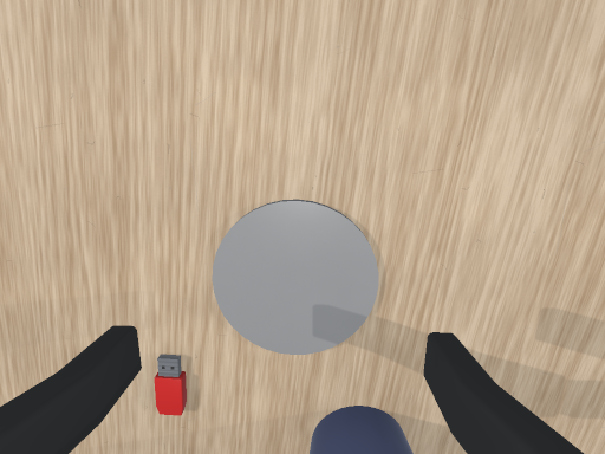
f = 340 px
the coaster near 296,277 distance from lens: 7.2 inches
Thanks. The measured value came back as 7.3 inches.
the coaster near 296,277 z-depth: 7.3 inches
